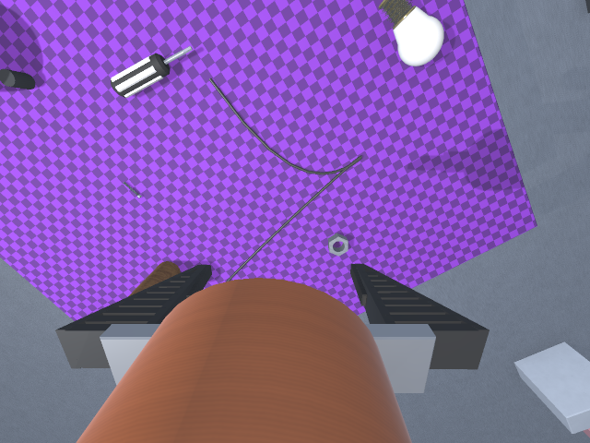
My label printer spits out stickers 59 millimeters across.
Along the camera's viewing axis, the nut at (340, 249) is 357 millimeters out.
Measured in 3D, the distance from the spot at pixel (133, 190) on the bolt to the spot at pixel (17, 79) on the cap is 152 millimeters.
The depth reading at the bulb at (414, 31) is 247 millimeters.
